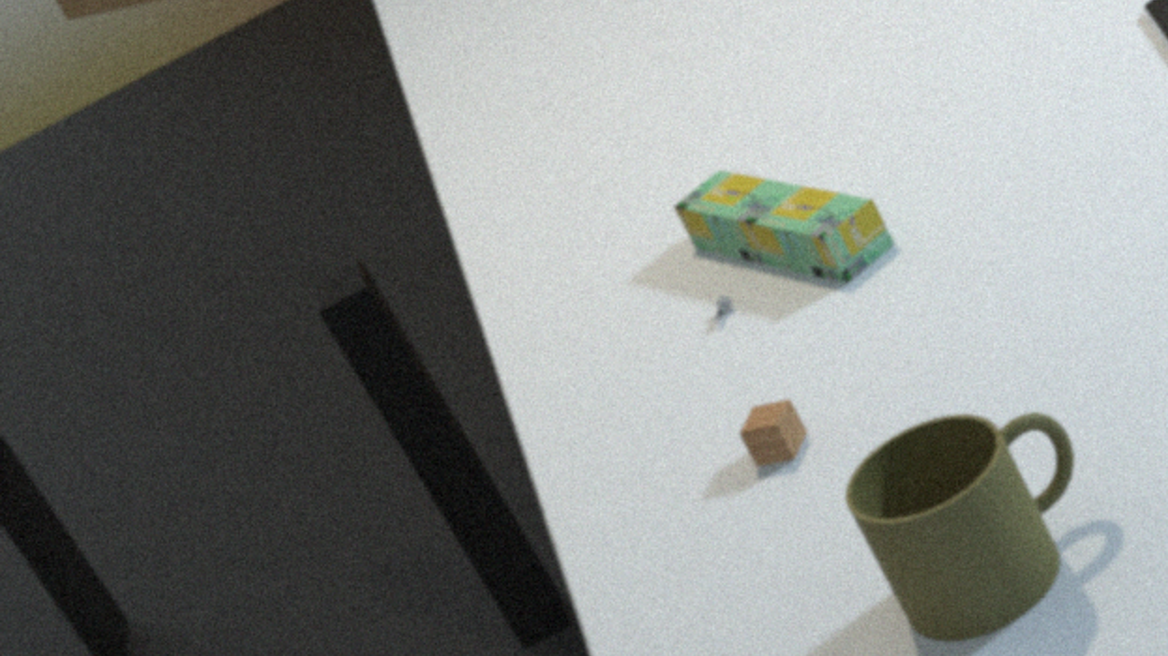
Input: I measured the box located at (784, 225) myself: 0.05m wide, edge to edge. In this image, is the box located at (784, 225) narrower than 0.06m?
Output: yes
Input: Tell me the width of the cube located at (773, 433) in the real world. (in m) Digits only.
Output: 0.03
